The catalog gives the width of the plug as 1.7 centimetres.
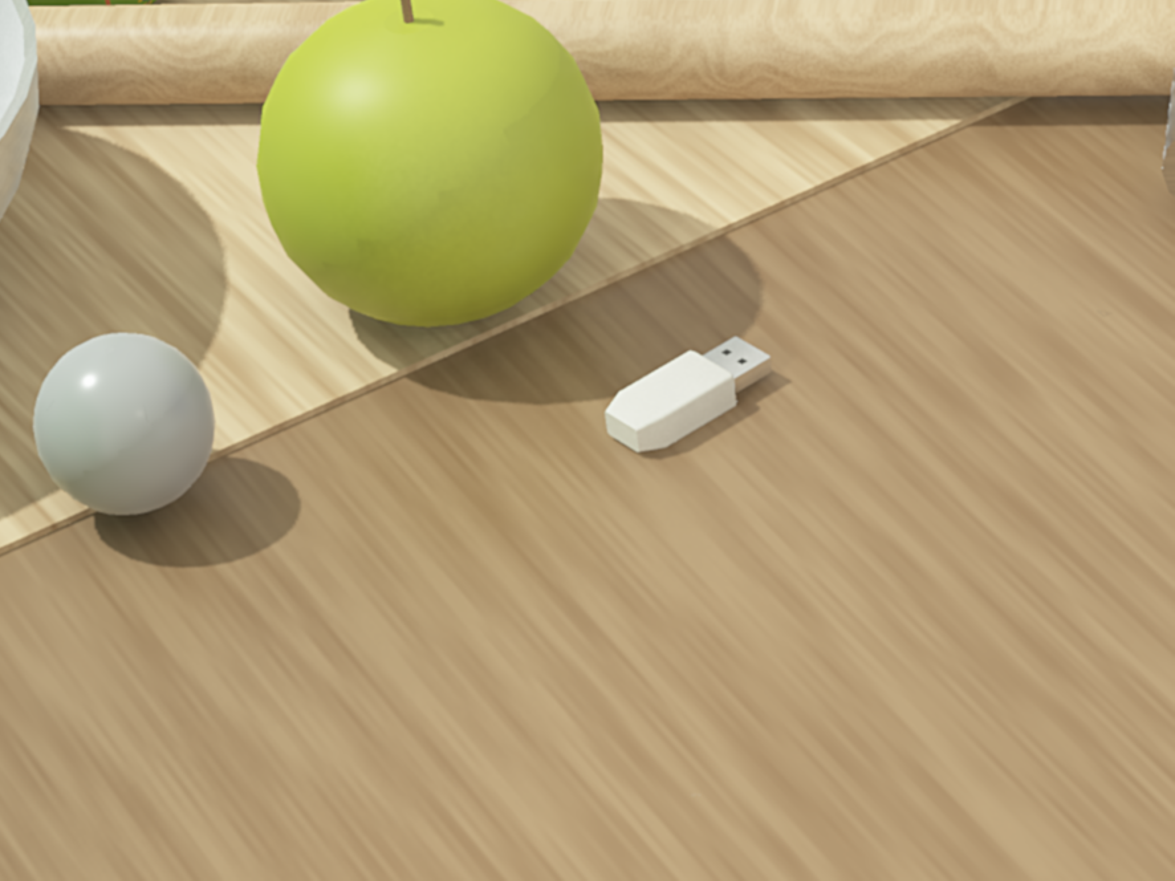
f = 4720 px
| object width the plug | 1.7 centimetres |
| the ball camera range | 105.5 centimetres |
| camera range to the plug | 107.7 centimetres |
